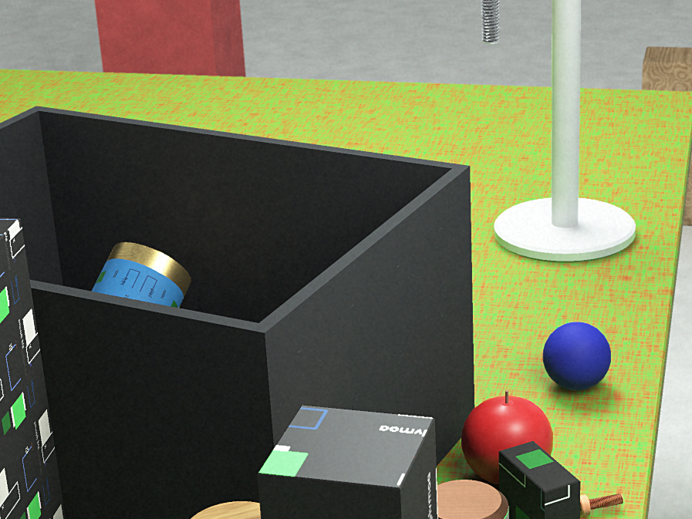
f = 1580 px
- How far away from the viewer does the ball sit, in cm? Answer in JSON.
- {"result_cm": 128.4}
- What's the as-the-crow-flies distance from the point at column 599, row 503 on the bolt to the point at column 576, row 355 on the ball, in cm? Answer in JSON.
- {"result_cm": 17.2}
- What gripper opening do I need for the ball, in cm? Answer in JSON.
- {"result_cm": 5.5}
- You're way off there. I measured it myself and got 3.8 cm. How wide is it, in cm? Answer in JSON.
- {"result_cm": 3.8}
